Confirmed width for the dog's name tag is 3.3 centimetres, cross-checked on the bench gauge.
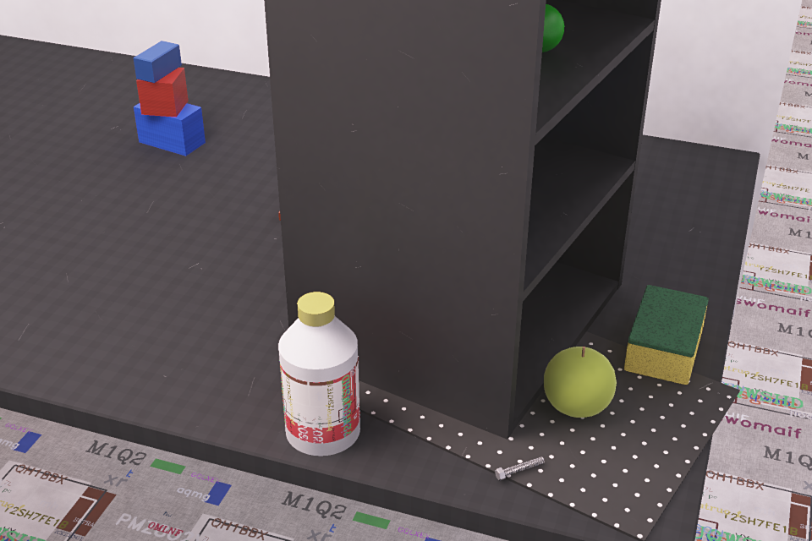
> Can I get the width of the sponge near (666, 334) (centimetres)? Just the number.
6.1
